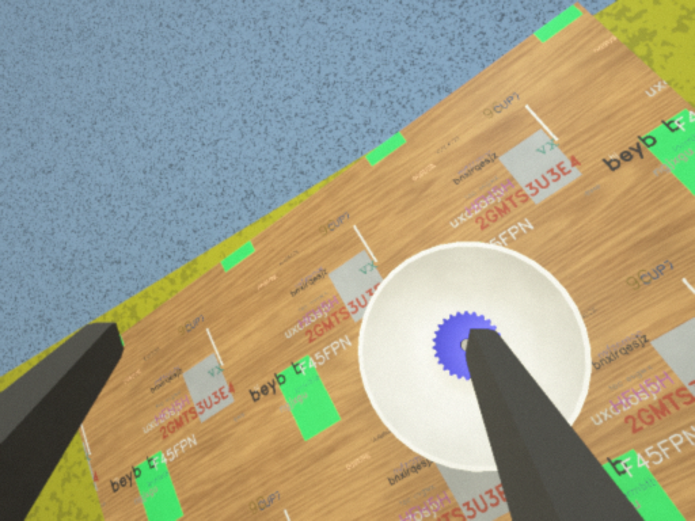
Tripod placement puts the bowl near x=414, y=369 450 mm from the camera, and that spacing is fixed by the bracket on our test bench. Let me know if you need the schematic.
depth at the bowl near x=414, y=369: 450 mm
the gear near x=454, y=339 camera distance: 431 mm
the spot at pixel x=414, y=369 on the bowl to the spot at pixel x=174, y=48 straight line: 2178 mm
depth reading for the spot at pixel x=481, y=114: 489 mm
